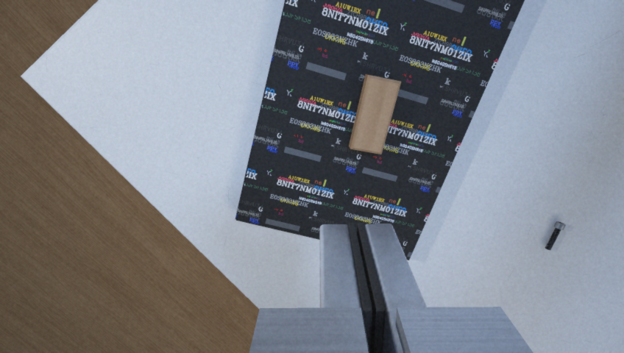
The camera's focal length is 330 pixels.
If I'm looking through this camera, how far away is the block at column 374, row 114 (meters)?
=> about 0.193 m
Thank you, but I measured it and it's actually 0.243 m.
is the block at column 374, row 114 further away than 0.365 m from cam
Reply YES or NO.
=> NO
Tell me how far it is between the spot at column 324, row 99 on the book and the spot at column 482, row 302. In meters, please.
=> about 0.265 m
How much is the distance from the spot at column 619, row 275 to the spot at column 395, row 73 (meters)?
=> about 0.315 m
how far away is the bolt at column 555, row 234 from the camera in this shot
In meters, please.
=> about 0.307 m
